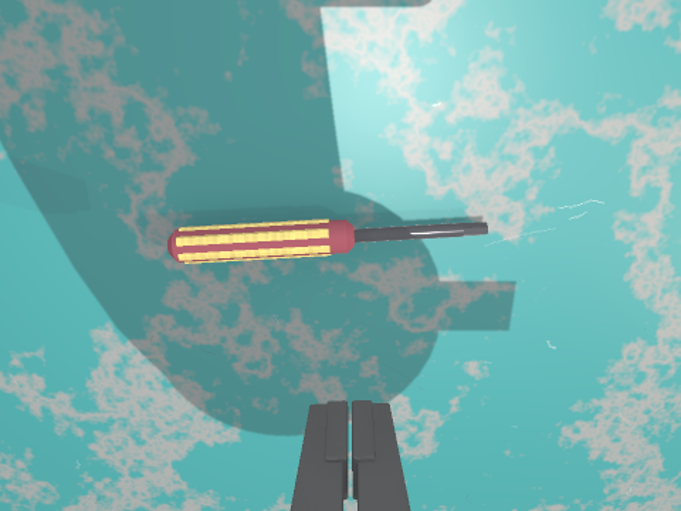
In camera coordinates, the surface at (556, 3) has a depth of 174 mm.
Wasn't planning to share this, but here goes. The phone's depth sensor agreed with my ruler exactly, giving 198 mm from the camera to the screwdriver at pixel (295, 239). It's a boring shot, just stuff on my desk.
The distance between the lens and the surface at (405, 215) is 207 mm.
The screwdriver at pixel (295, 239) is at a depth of 198 mm.
